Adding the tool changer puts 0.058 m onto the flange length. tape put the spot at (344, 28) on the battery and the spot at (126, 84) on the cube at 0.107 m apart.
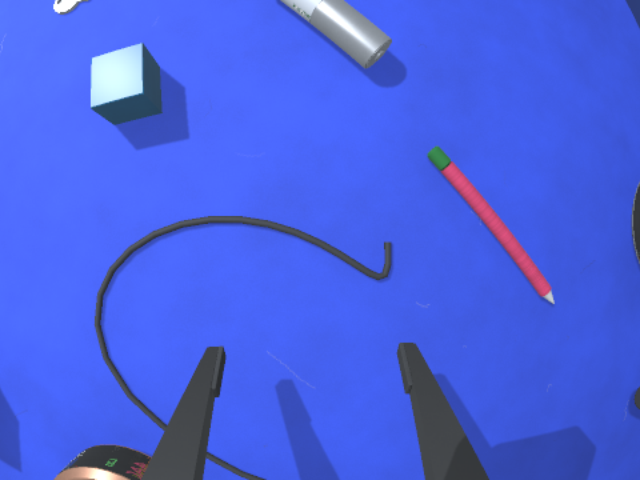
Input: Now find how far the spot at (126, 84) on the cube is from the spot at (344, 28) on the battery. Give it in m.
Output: 0.107 m
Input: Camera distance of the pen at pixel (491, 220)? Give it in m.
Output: 0.18 m
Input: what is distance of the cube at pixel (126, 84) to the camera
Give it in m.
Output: 0.148 m
